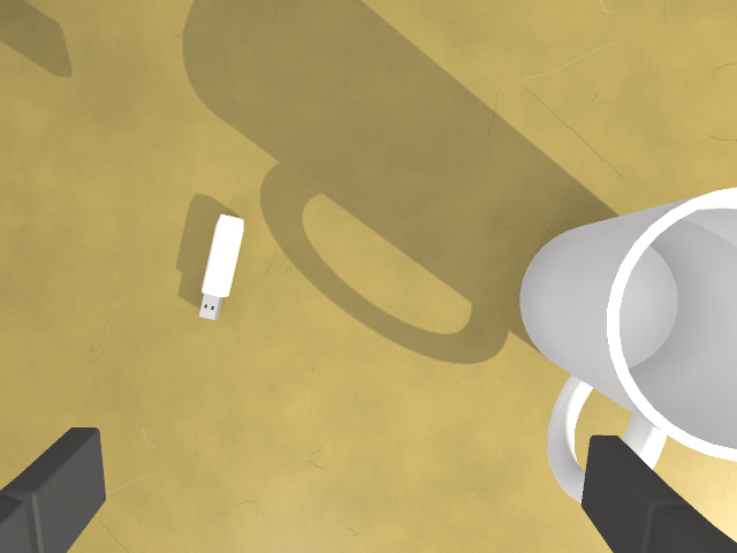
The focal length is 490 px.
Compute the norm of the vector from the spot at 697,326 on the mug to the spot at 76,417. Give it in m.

Approx. 0.298 metres

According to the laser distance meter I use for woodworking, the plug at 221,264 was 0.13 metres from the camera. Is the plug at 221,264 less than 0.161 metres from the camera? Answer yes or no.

Yes

